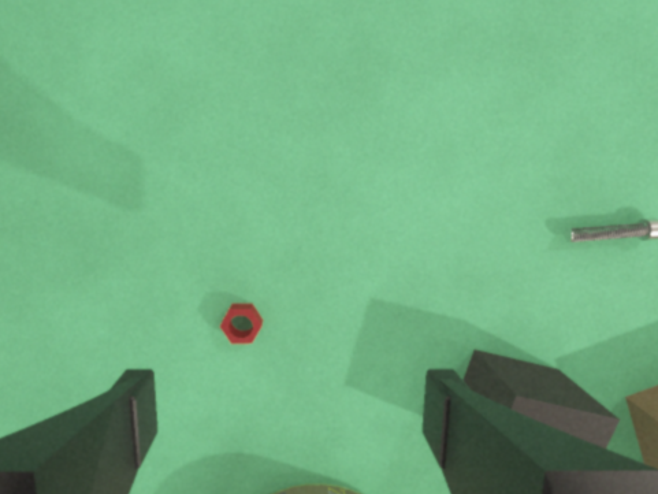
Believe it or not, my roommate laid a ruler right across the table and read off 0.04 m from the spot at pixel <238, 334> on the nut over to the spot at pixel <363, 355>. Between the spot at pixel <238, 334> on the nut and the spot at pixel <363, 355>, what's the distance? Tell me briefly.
I'll go with the given 0.04 m.
